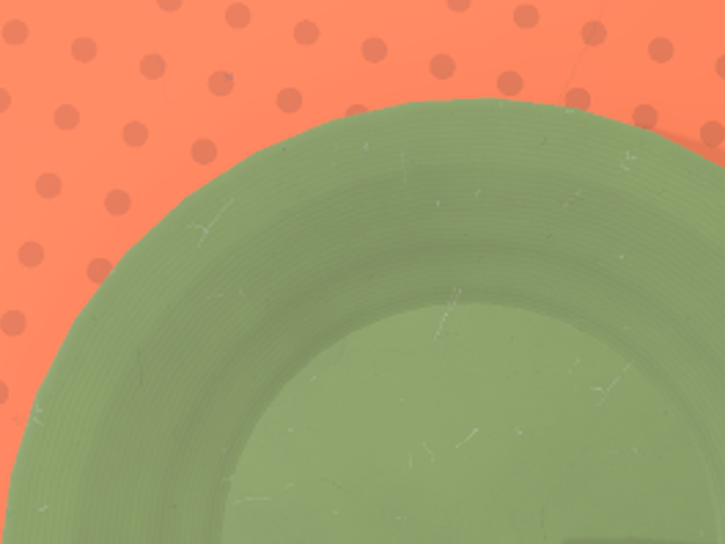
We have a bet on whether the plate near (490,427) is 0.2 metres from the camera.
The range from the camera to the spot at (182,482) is 0.18 metres.
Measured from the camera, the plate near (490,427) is 0.19 metres away.
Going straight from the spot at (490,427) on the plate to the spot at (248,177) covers 0.08 metres.
